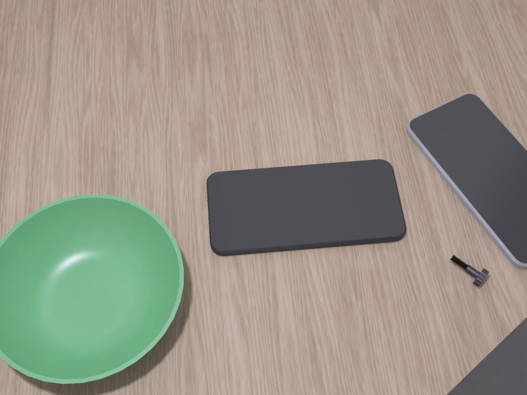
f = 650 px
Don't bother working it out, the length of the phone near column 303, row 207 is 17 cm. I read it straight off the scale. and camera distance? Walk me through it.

True size = 17.0 cm (your figure)
Opposite edges: (208, 214), (400, 199)
Size in pixels = sqrt((400 - 208)^2 + (214 - 199)^2) = 193 px
Distance = focal length * true size / size in pixels = 650 * 17.0 / 193 = 57.3 cm
